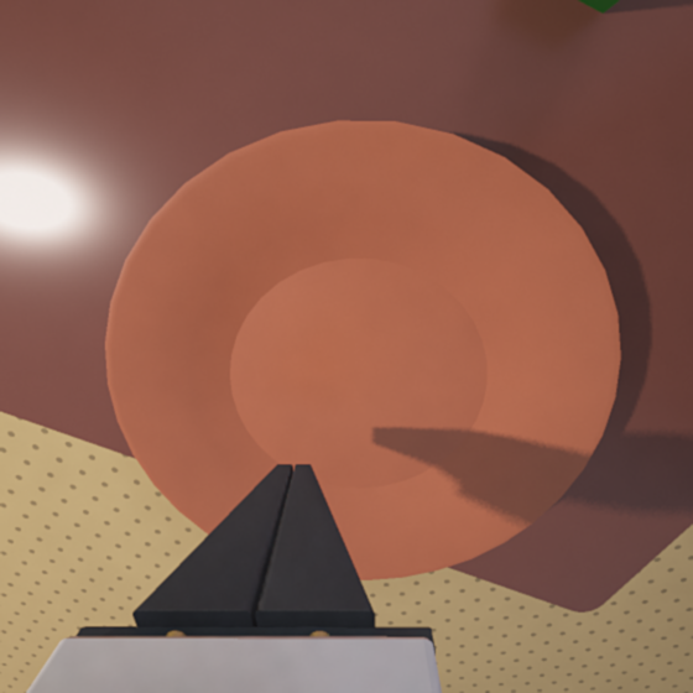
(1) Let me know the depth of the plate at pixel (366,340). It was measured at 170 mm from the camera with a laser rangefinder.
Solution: 170 mm
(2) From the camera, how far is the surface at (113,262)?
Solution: ~163 mm
